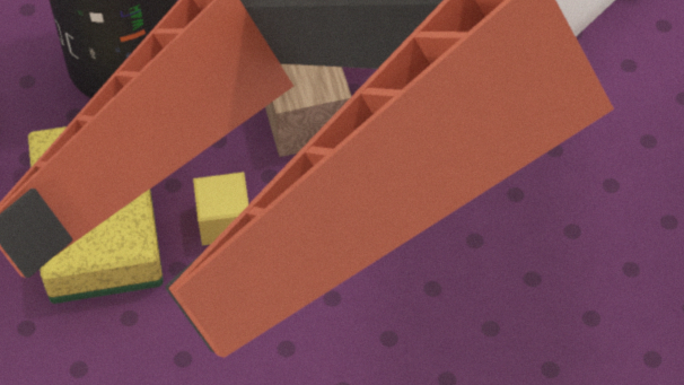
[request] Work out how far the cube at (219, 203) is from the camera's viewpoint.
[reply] Roughly 0.76 m.
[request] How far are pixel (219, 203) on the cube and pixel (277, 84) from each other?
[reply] Roughly 0.33 m.
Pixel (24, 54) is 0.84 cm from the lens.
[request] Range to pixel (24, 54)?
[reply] It looks closer to 0.84 m, so I'd double-check that 0.84 cm.
